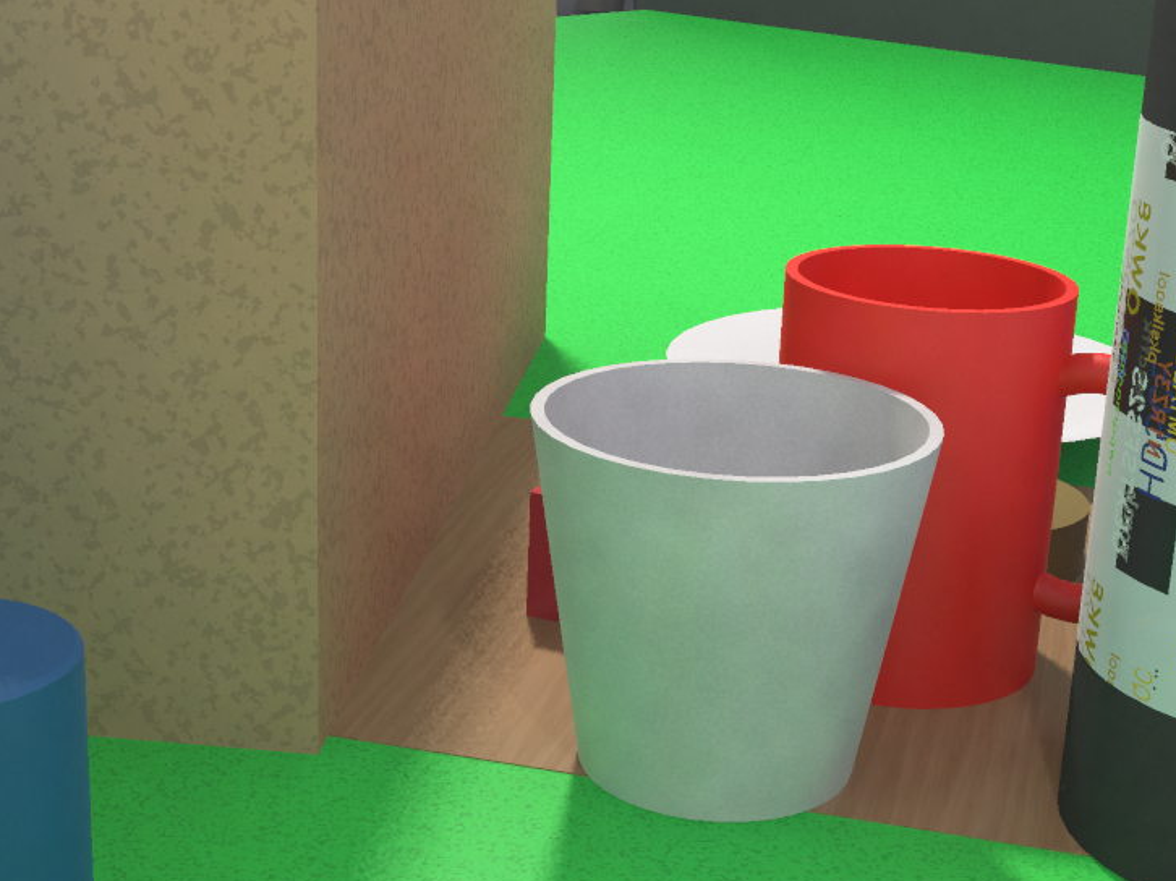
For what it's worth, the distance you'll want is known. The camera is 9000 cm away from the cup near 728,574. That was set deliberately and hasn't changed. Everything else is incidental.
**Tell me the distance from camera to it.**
9000 cm can't be right. It looks like about 41.6 cm.

